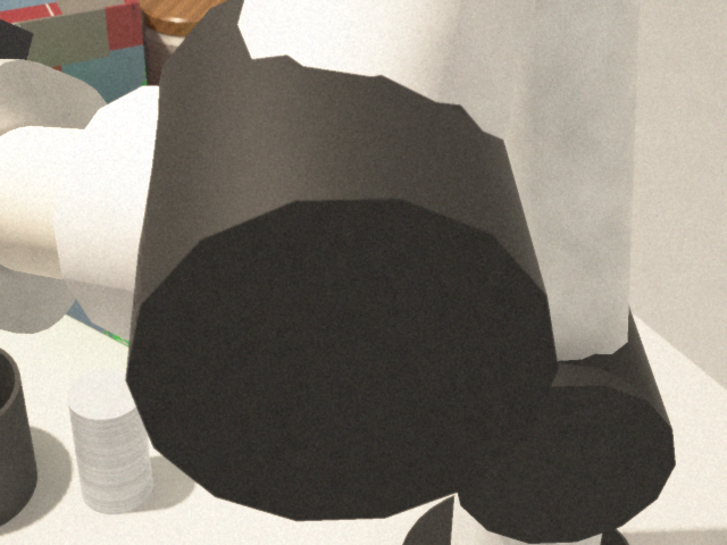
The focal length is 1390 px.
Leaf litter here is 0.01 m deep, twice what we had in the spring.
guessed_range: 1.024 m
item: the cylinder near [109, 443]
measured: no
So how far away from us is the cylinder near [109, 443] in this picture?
0.781 m or so.

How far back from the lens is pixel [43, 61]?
Approximately 0.957 m.

